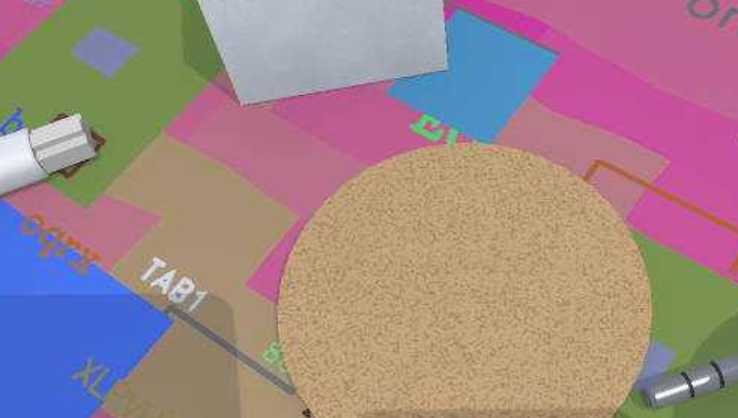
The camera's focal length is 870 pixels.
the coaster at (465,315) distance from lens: 21.8 cm
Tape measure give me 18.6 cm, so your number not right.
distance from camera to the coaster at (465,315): 18.6 cm
